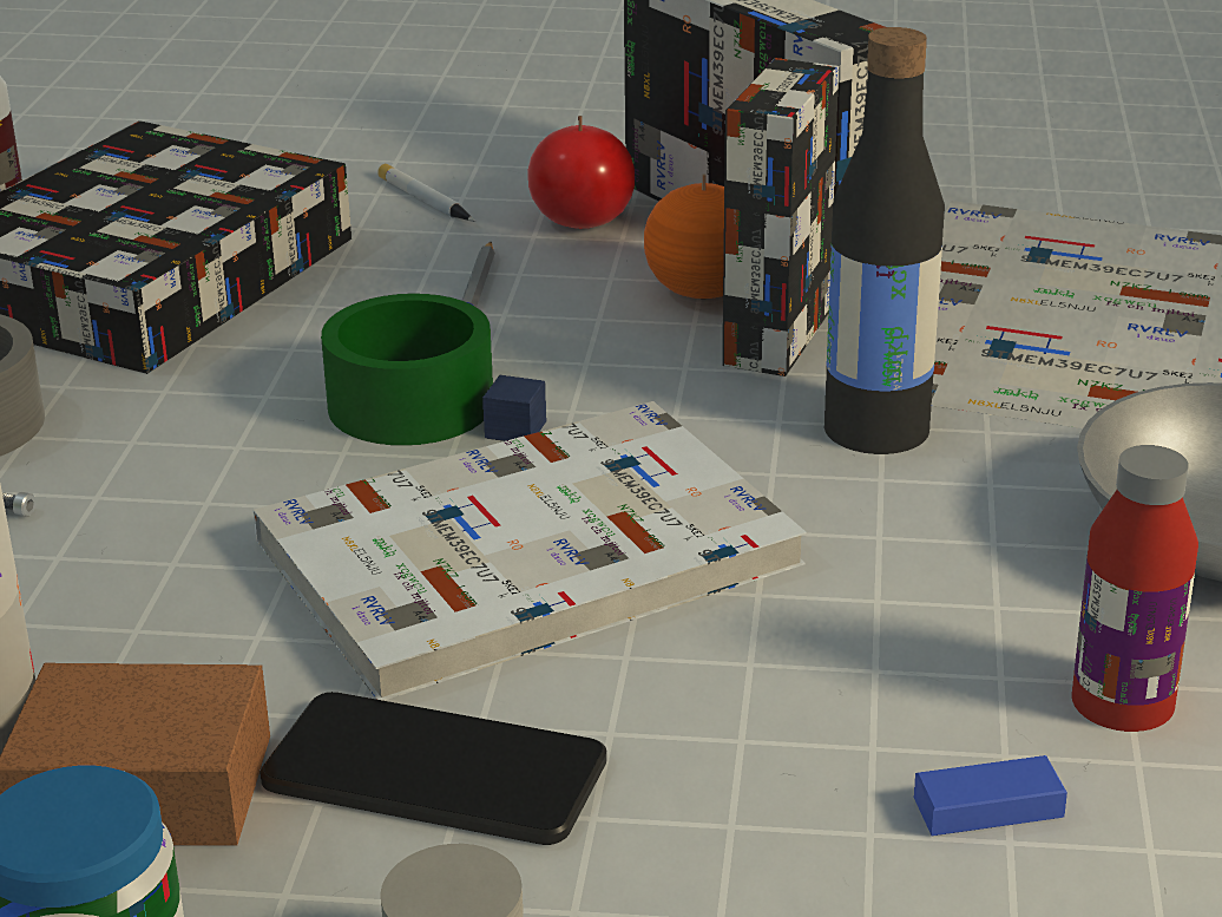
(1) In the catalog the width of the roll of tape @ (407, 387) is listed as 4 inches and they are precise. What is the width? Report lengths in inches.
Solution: 4 inches.
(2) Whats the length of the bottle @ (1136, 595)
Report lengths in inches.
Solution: 6 inches.
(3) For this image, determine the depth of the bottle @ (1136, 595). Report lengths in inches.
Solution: 41 inches.
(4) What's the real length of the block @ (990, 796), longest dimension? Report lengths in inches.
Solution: 3 inches.
